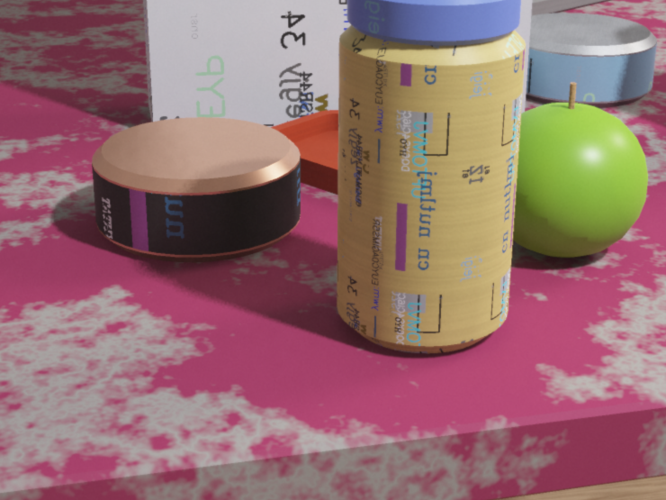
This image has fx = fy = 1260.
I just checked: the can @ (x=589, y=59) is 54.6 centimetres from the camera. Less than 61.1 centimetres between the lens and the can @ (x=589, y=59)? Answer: Yep
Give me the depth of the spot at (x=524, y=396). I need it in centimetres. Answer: Approximately 32.9 centimetres
